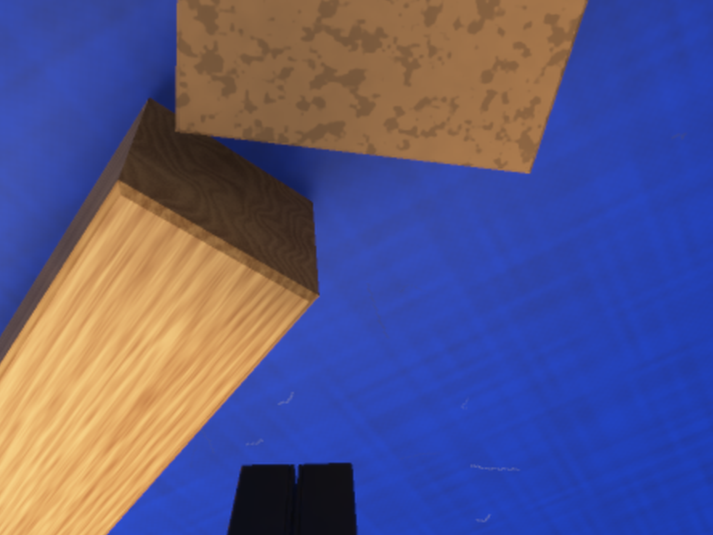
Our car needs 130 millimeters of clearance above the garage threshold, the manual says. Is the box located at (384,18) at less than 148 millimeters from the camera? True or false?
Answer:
true
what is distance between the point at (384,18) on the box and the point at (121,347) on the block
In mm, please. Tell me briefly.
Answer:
80 millimeters or so.
